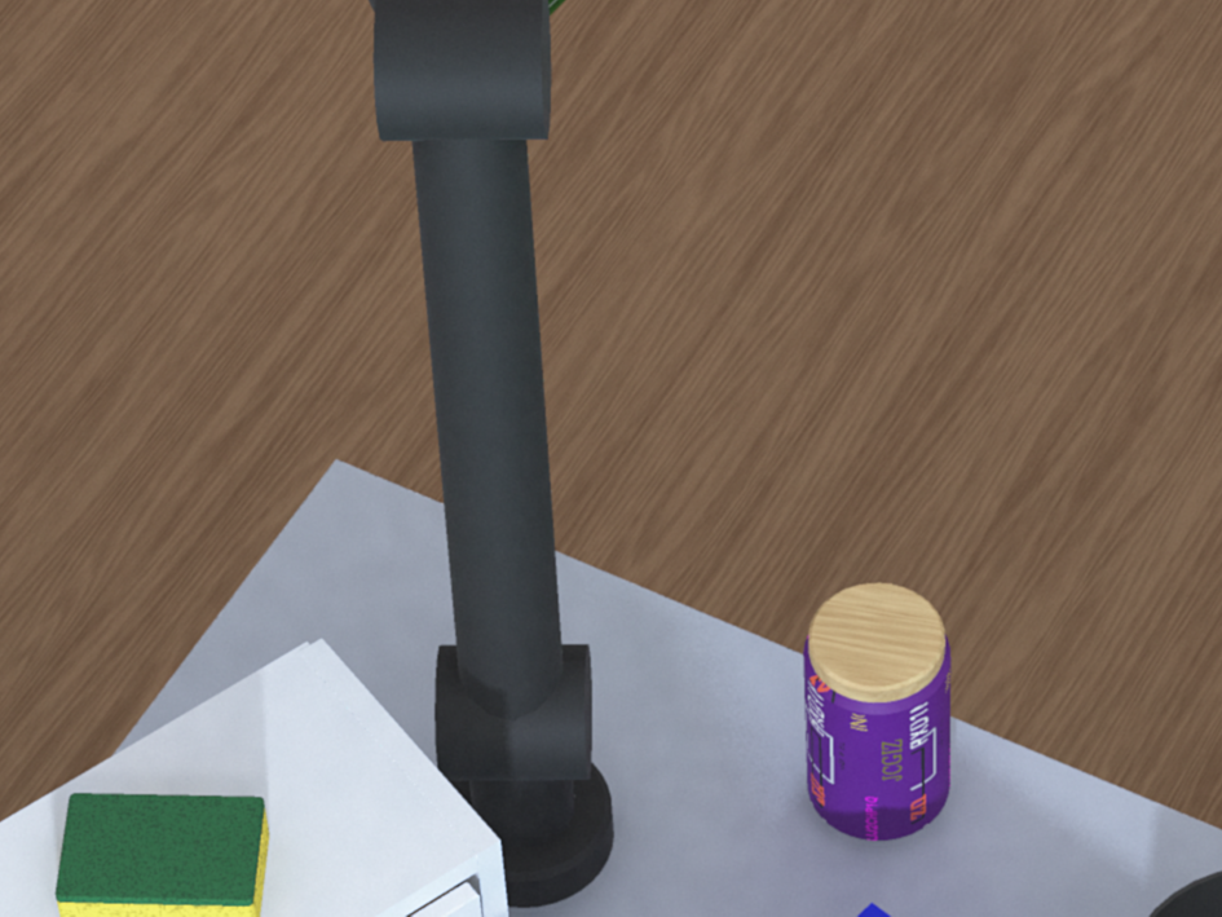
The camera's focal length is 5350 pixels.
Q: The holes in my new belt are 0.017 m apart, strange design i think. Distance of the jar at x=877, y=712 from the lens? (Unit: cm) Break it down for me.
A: Actual span ≈ 8.3 cm
Opposite edges: (806, 712), (949, 712)
Apparent span = 949 − 806 = 143 px
Distance from the camera = focal length × actual span / apparent span = 5350 × 8.3 / 143 = 310.5 cm
